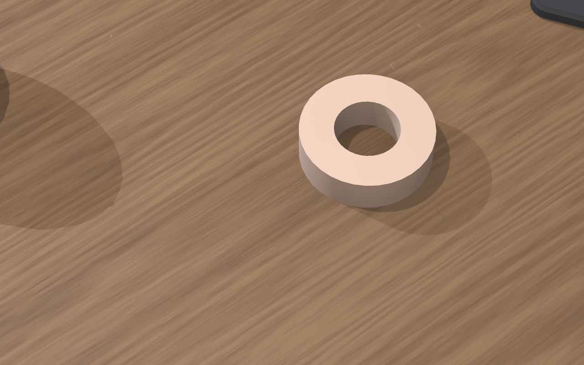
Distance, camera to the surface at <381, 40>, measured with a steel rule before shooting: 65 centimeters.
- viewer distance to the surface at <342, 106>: 60.3 centimeters
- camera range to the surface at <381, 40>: 65 centimeters
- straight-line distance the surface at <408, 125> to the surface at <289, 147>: 6 centimeters
